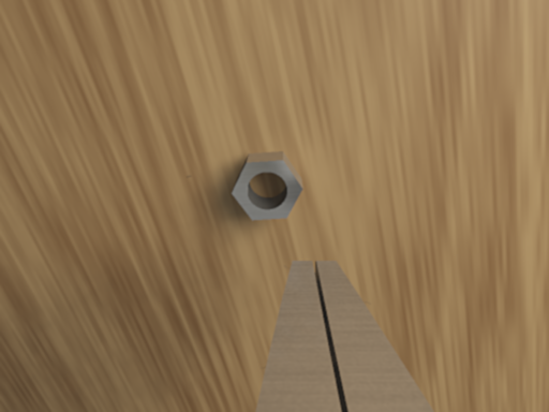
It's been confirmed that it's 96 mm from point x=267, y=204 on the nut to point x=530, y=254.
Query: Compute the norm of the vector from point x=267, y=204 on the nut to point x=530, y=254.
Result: I'll go with the given 96 mm.
